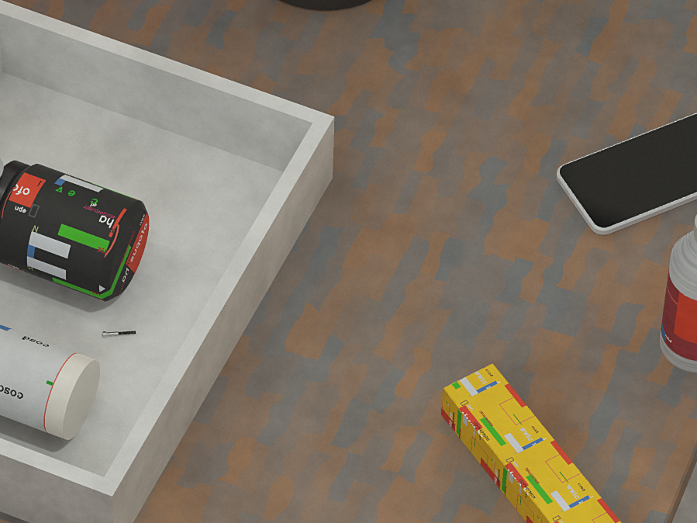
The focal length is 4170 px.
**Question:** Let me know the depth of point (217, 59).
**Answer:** roughly 3.4 m

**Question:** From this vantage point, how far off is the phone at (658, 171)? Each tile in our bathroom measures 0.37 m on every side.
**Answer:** roughly 3.33 m

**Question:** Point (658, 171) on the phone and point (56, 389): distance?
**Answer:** roughly 0.54 m

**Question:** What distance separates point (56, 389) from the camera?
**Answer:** roughly 3.11 m

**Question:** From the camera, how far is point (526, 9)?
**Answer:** roughly 3.44 m

